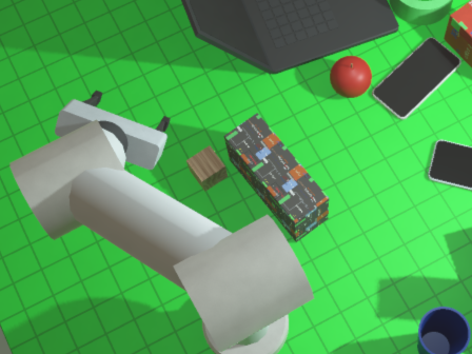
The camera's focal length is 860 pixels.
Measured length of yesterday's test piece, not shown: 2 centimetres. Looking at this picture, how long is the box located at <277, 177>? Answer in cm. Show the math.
Depth ≈ 128.4 cm
Opposite edges: (237, 127), (317, 226)
Size in the image = √((317 − 237)² + (226 − 127)²) = 127 px
Real size = depth × size in the image / focal length = 128.4 × 127 / 860 = 19.0 cm
